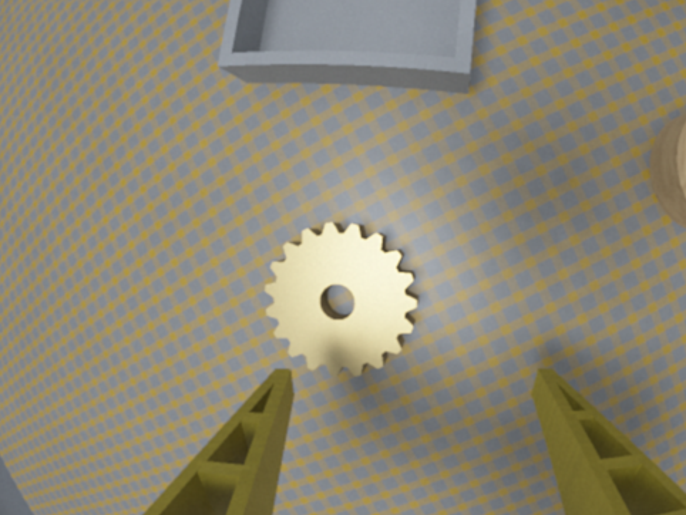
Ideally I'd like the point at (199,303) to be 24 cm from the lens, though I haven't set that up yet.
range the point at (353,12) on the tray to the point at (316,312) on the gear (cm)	11
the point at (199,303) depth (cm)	18
